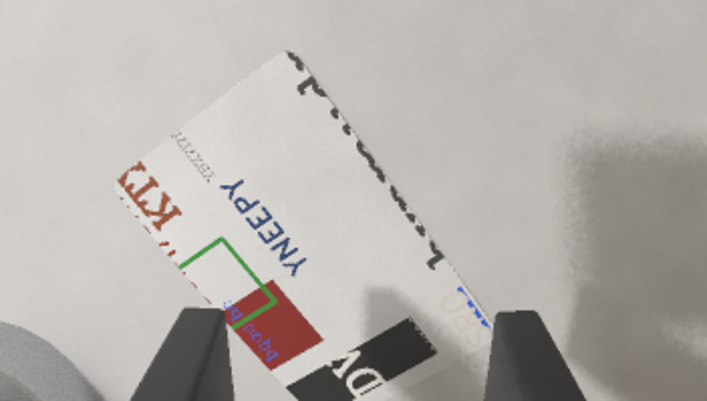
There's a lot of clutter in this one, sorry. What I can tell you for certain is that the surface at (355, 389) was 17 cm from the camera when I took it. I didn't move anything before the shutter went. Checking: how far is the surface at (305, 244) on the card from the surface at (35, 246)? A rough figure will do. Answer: 7 cm
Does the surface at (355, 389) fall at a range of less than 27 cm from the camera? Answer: Yep
